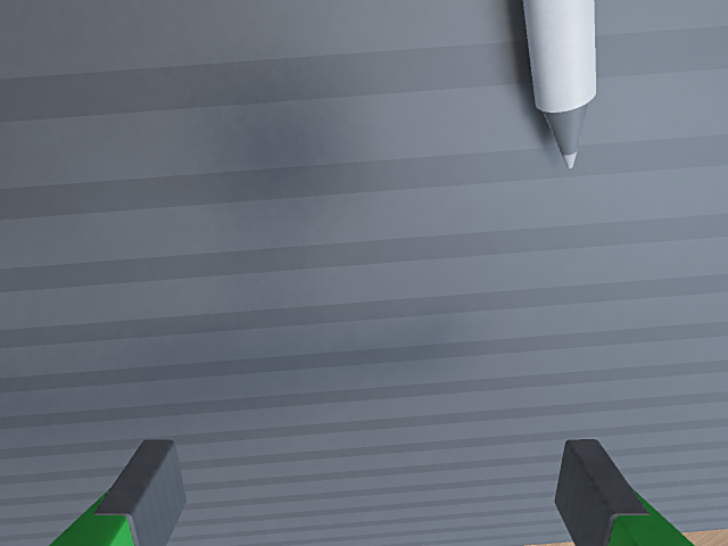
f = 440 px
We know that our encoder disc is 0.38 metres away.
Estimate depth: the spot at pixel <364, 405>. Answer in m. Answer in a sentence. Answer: The depth is 0.255 metres.
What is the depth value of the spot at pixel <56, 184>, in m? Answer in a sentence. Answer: It's roughly 0.149 metres from the lens.
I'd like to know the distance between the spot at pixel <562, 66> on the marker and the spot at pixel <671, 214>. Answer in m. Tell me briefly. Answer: approx 0.094 metres
